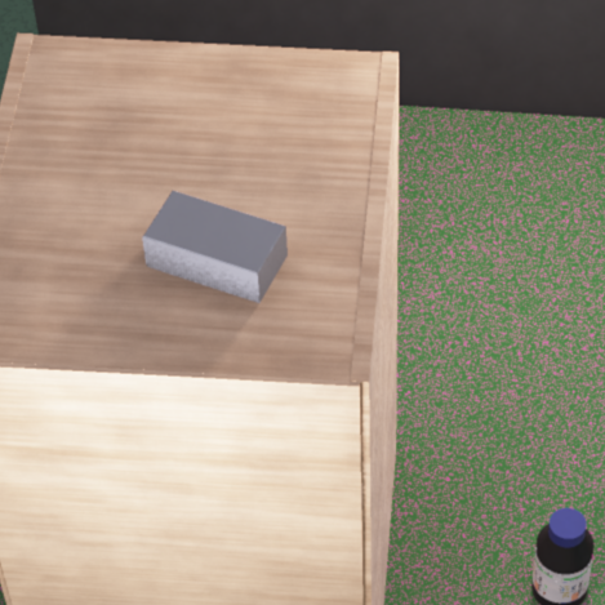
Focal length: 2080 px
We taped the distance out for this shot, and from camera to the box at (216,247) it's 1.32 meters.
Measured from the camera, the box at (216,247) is 1.32 meters away.
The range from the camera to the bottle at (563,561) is 1.67 meters.
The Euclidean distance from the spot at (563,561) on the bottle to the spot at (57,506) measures 0.46 meters.
